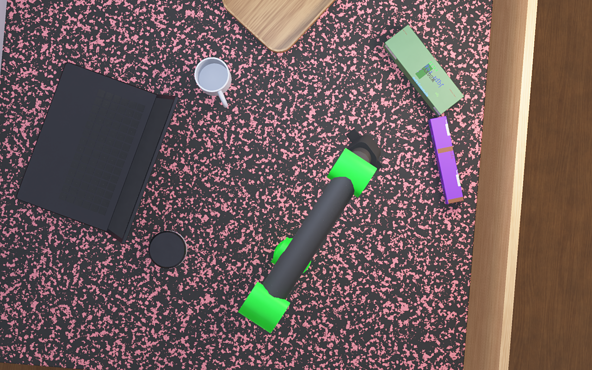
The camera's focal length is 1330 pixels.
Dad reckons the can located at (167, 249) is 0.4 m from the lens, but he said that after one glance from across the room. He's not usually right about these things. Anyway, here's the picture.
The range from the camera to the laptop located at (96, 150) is 3 m.
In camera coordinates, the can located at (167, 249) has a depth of 3 m.
